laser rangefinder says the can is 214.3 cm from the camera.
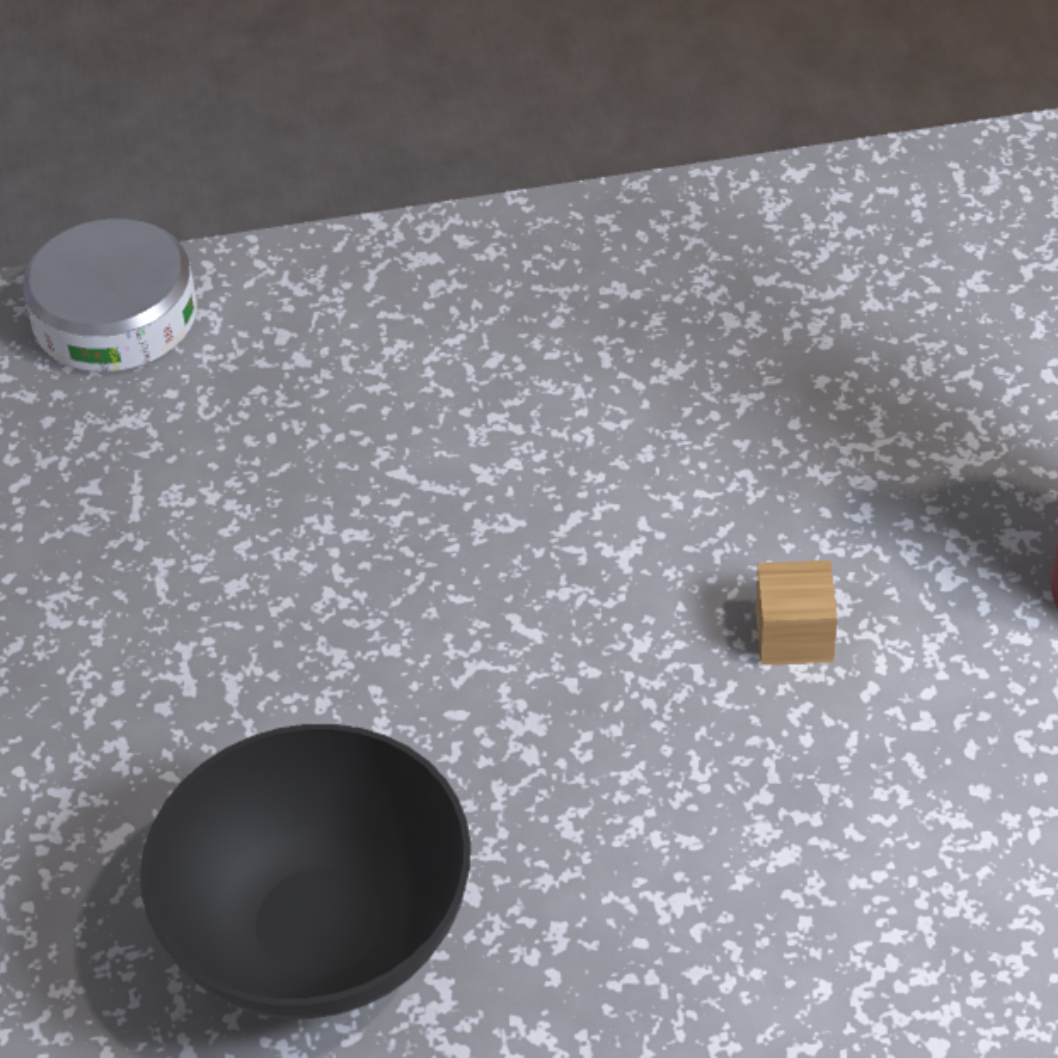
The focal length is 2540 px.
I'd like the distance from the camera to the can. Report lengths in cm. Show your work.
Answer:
Depth = 214.3 cm (as stated)
So the depth is 214.3 cm.
